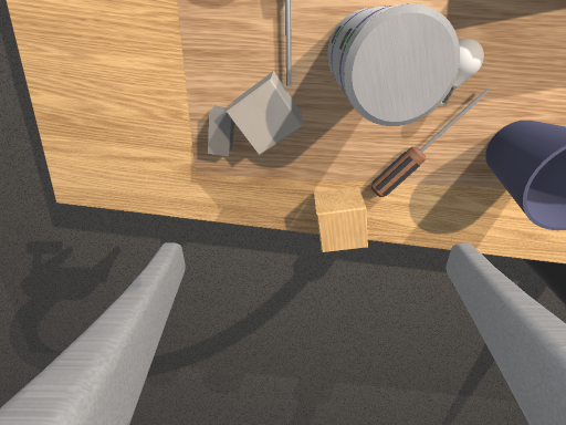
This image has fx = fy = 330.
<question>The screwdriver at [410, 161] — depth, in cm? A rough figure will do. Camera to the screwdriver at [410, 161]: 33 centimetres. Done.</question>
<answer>Using the given value, 33 centimetres.</answer>
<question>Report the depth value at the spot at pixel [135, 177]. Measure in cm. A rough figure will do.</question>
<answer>That's 37 centimetres.</answer>
